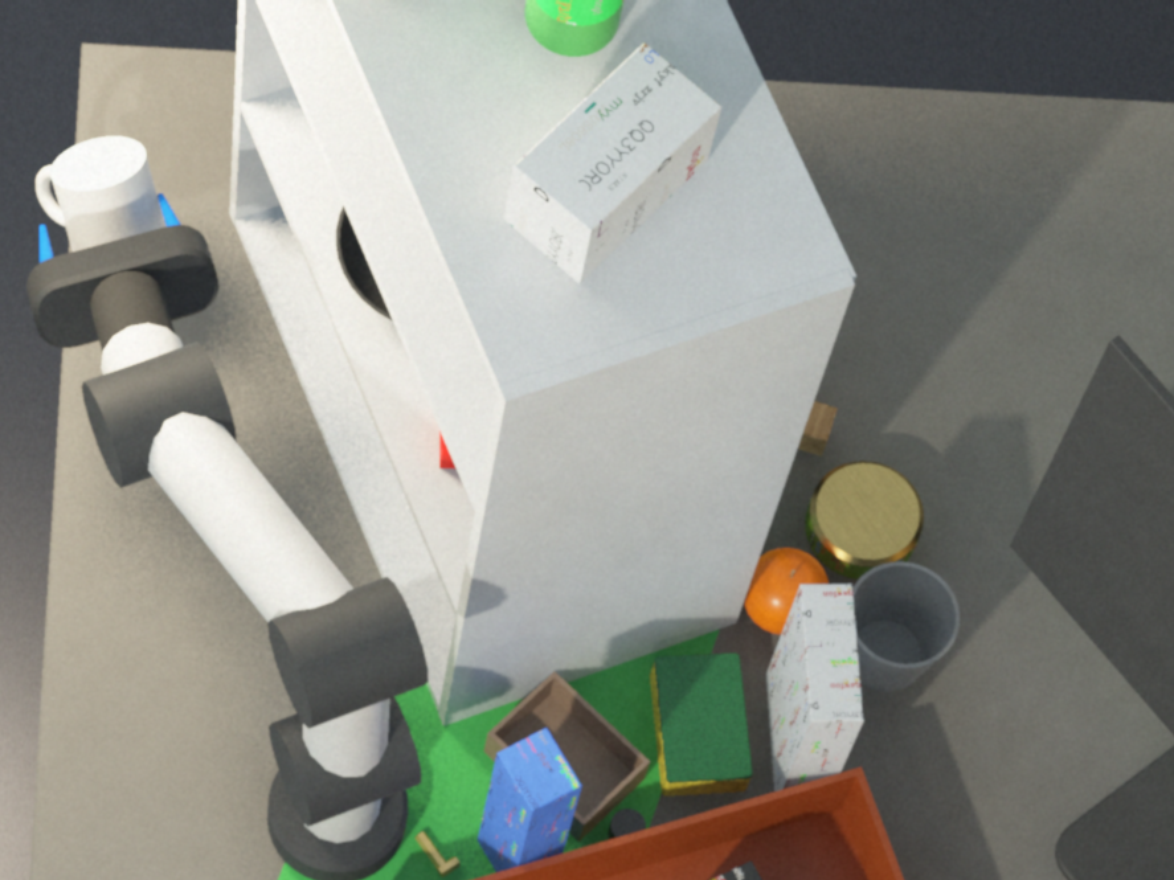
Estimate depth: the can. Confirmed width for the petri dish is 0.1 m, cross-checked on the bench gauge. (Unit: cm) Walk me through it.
True span ~ 8.9 cm
Edge pixels: (808, 537), (918, 497)
Apparent span = sqrt((918 - 808)**2 + (537 - 497)**2) = 117 px
Focal length ~ 4290 px
Depth = focal length * true span / apparent span = 4290 * 8.9 / 117 = 326.3 cm
